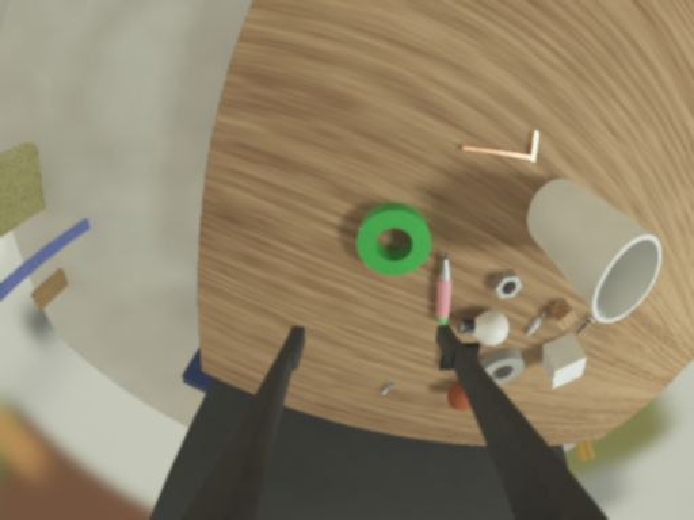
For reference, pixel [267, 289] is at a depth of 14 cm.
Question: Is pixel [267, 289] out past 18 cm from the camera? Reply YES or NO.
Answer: NO

